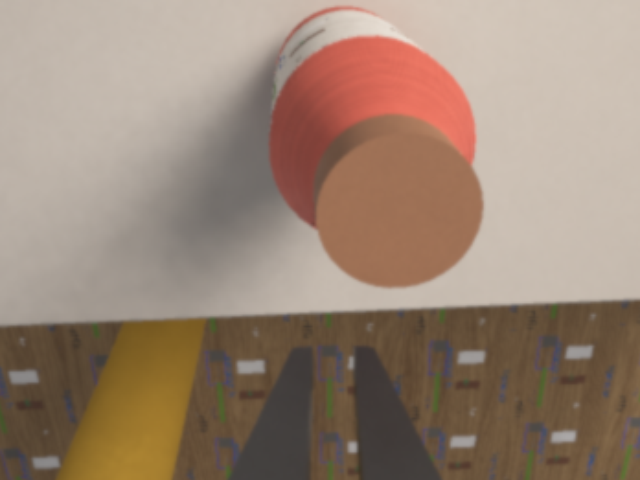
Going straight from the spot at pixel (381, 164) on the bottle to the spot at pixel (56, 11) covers 15.8 cm.
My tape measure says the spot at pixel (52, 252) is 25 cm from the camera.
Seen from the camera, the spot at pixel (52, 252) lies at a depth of 25 cm.
